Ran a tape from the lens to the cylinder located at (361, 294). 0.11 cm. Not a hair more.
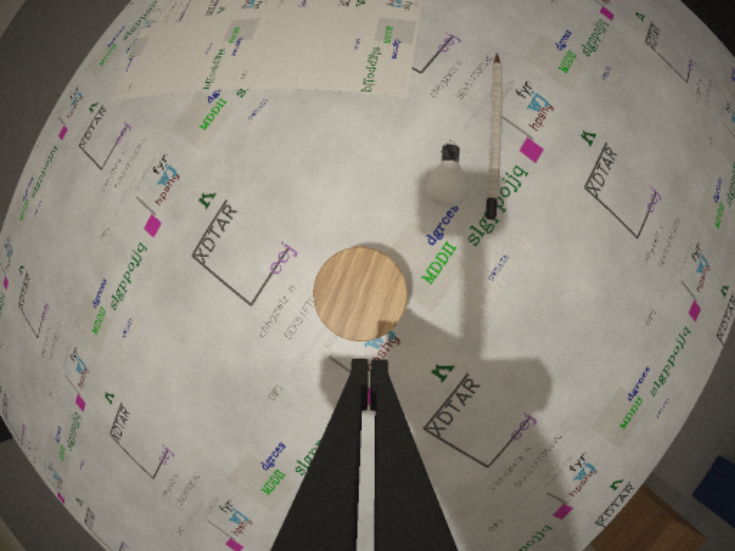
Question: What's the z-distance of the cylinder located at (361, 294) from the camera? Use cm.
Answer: 0.11 cm can't be right. It looks like about 19.4 cm.

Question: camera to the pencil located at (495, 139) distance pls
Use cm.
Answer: About 21 cm

